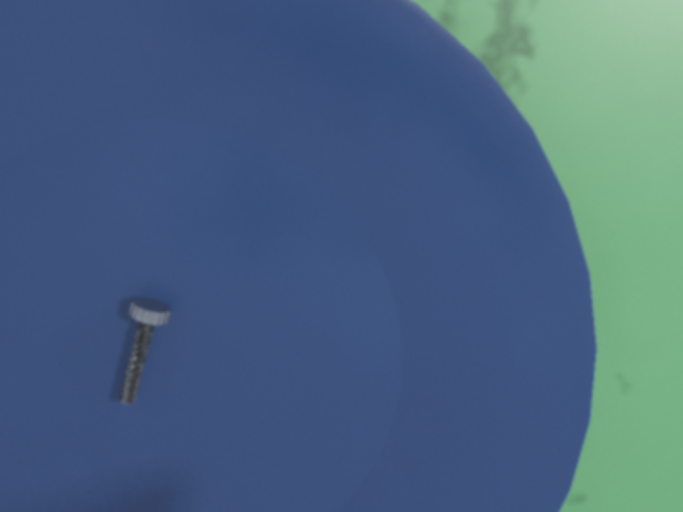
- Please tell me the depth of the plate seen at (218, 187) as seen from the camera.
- roughly 265 millimeters
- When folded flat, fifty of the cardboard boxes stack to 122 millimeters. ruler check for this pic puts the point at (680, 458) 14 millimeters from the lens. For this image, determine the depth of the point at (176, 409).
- roughly 282 millimeters
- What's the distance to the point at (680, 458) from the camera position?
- Roughly 295 millimeters. The 14 millimeters figure must have the wrong number or unit.
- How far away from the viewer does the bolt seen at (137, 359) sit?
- roughly 269 millimeters
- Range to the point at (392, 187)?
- roughly 262 millimeters
